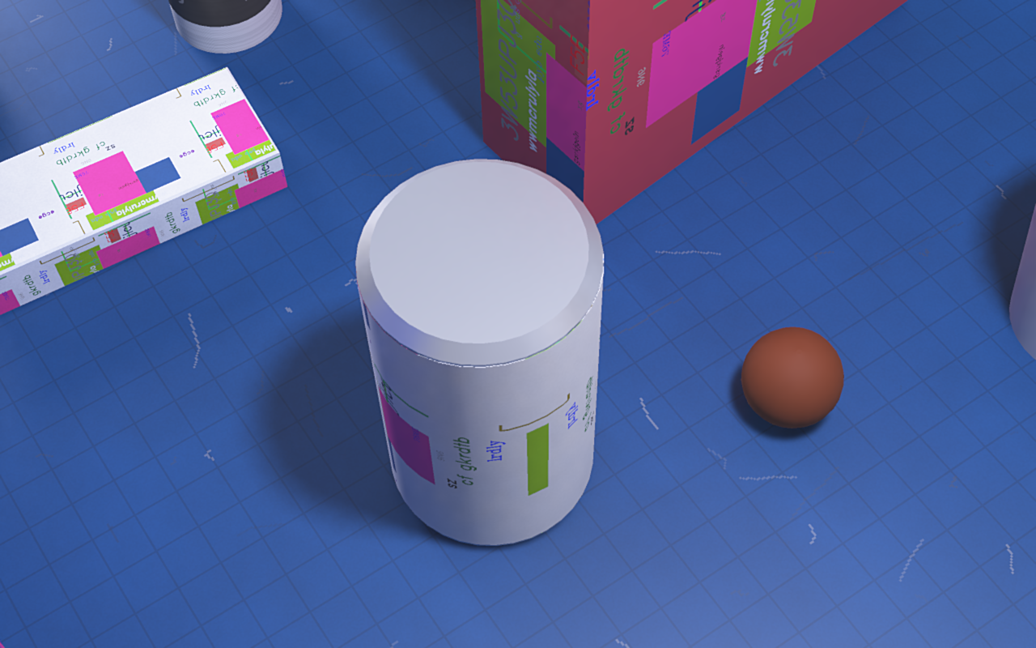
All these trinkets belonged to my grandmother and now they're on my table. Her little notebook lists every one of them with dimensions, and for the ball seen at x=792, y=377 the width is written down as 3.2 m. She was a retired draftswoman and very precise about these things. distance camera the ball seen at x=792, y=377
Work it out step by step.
3.2 m can't be right, so I'll go by the picture.
Real size ≈ 3.2 cm
Opposite edges: (756, 342), (828, 413)
Size in the image = sqrt((828 - 756)^2 + (413 - 342)^2) = 101 px
Focal length ≈ 1580 px
Distance = focal length * real size / size in the image = 1580 * 3.2 / 101 = 50.1 cm
